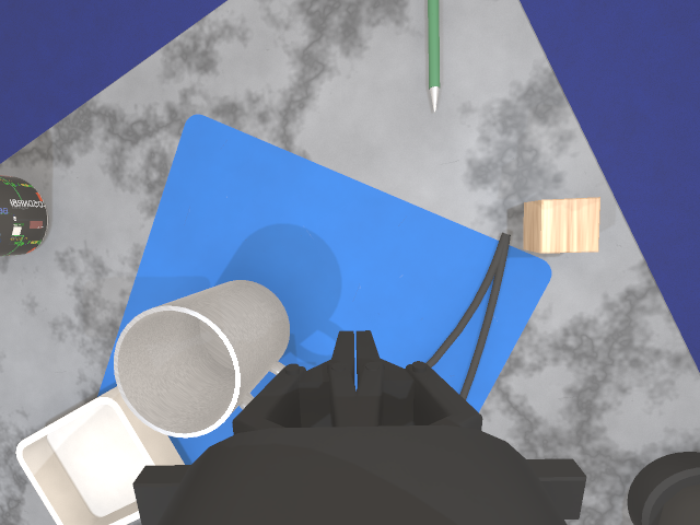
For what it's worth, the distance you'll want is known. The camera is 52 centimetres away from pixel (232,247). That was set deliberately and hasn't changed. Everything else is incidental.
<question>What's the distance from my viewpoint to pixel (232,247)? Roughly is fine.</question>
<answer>52 centimetres.</answer>
